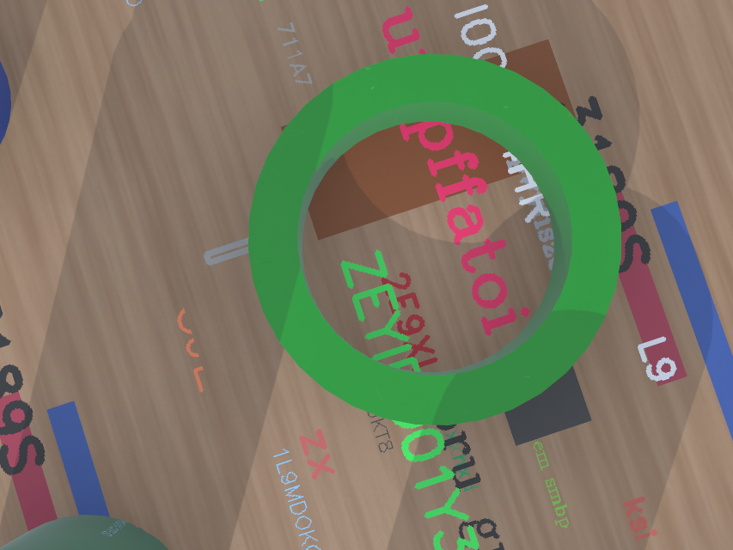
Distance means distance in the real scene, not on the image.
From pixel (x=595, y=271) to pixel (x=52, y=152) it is 16.4 centimeters.
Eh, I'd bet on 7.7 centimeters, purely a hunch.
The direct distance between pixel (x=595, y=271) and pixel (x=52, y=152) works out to 16.4 centimeters.
